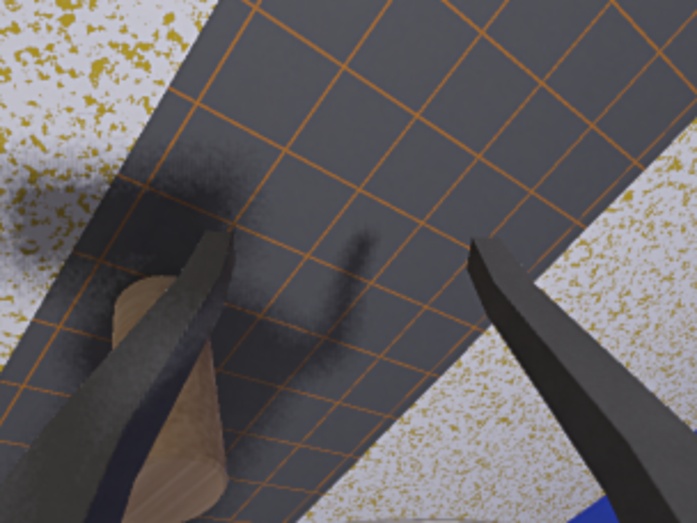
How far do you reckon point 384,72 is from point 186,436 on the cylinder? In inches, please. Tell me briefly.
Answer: My estimate is 5.4 inches.
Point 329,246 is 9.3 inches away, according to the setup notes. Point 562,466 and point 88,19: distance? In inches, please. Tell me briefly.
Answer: 16.8 inches
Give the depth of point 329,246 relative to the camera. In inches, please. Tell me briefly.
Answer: 9.3 inches.
